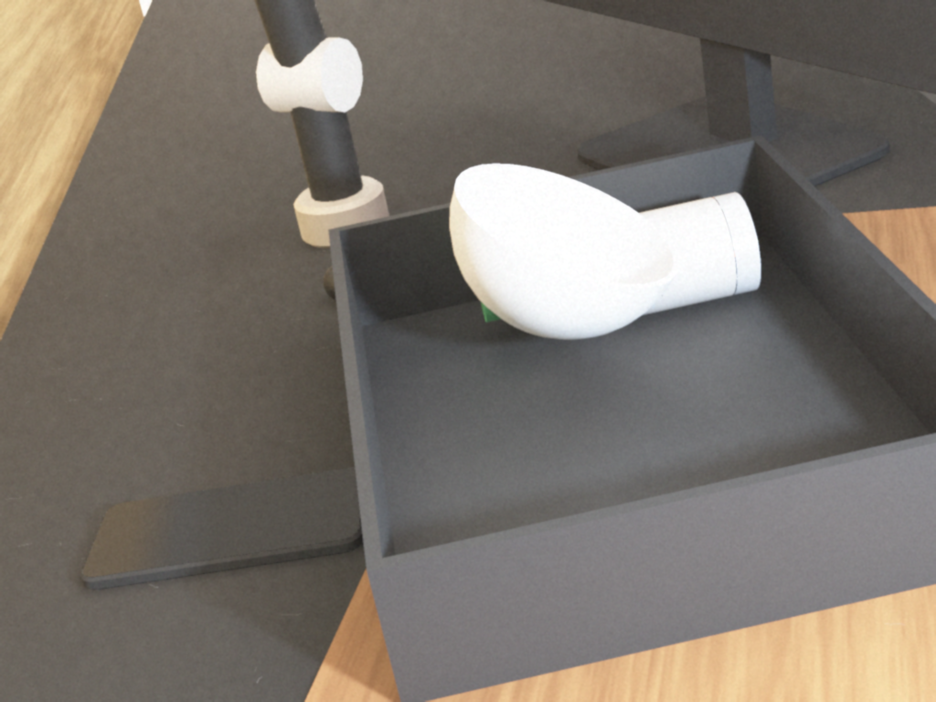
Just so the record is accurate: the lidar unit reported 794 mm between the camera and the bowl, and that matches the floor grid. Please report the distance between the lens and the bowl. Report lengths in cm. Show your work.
Depth = 79.4 cm (given)
There's nothing to calculate: the depth is 79.4 cm.
